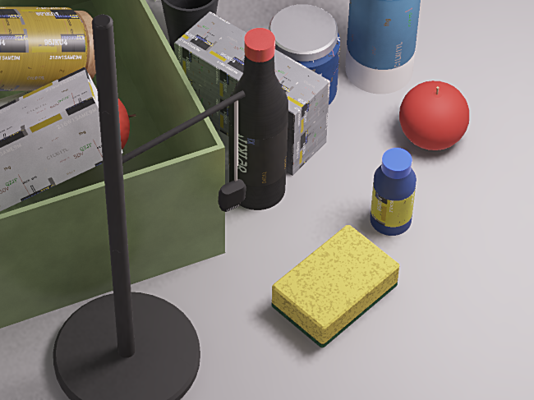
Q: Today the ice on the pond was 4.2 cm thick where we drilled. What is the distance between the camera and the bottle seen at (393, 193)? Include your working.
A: Physical size ≈ 4.2 cm
Endpoints: (372, 189), (414, 193)
Size in pixels = √((414 - 372)² + (193 - 189)²) = 42 px
Focal length ≈ 1850 px
Depth = focal length · physical size / size in pixels = 1850 · 4.2 / 42 = 185.0 cm
